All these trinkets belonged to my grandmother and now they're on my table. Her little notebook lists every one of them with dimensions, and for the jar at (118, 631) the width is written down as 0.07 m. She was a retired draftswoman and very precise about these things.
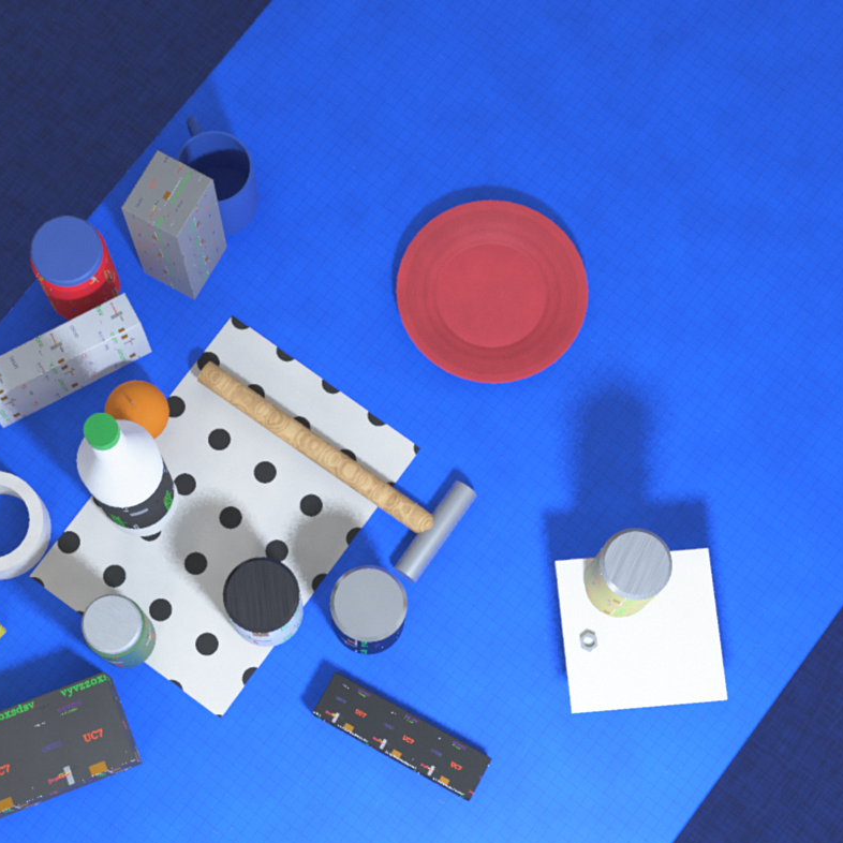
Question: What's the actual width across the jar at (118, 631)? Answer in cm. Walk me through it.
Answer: Physical size ≈ 7.0 cm (as stated)
Answer: 7.0 cm
